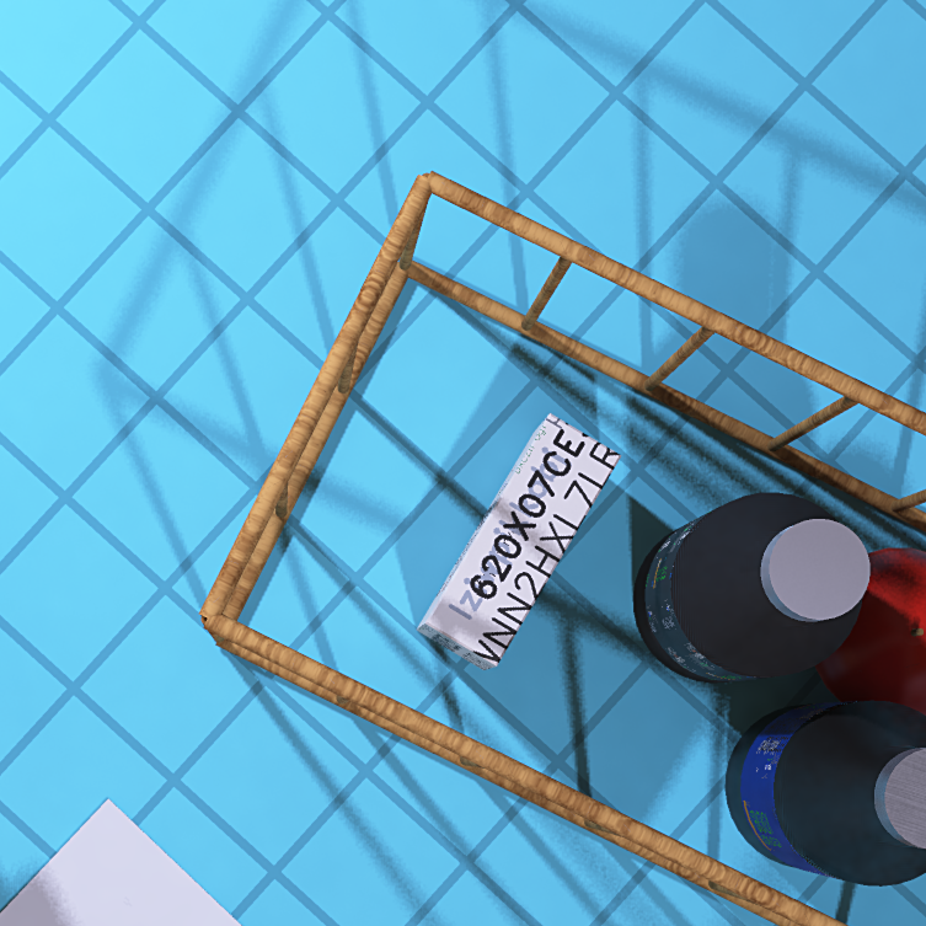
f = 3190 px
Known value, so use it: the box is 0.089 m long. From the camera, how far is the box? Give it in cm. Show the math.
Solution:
Real span = 8.9 cm (given)
Edge pixels: (453, 652), (584, 433)
Apparent span = sqrt((584 - 453)^2 + (652 - 433)^2) = 255 px
Depth = focal length * real span / apparent span = 3190 * 8.9 / 255 = 111.3 cm
